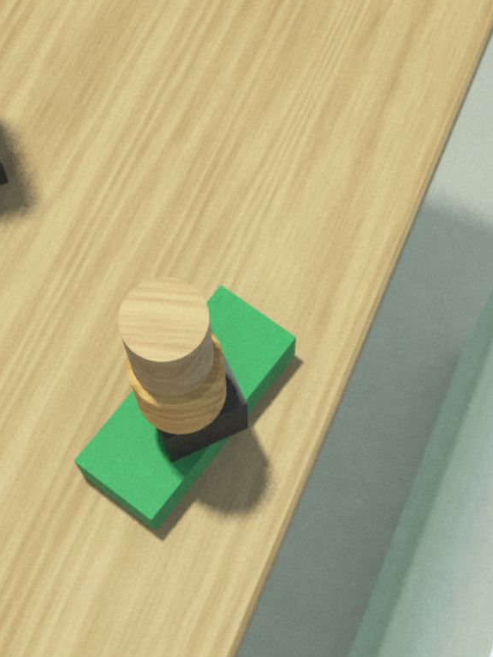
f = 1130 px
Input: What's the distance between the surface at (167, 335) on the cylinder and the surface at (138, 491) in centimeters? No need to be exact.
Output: Around 10 centimetres.
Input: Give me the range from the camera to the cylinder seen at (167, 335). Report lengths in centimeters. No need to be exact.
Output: Around 33 centimetres.
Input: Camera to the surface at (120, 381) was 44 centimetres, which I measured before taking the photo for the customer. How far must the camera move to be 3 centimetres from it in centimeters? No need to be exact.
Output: 41 centimetres.
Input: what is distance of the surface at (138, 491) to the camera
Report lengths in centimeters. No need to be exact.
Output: Around 40 centimetres.
